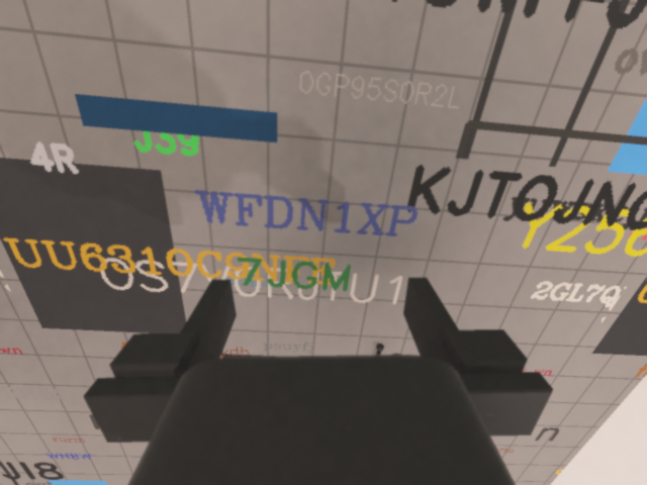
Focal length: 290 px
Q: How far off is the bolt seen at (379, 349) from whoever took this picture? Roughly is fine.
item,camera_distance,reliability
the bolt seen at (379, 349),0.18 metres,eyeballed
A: Approximately 0.19 metres
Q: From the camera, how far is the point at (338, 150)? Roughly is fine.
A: Approximately 0.14 metres
